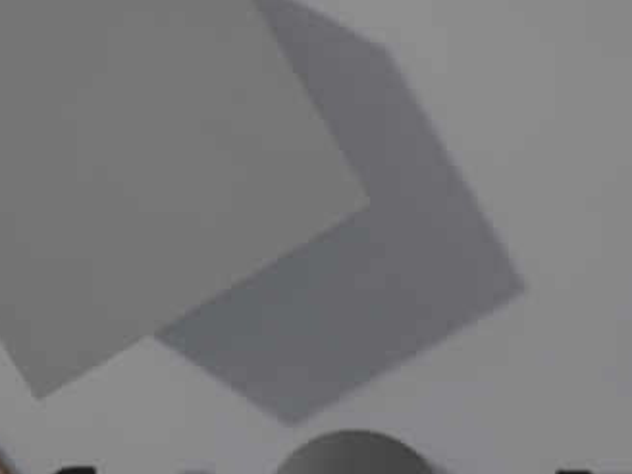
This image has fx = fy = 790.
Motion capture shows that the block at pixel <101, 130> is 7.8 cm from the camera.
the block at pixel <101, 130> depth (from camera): 7.8 cm
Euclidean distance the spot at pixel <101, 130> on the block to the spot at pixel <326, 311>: 5.1 cm
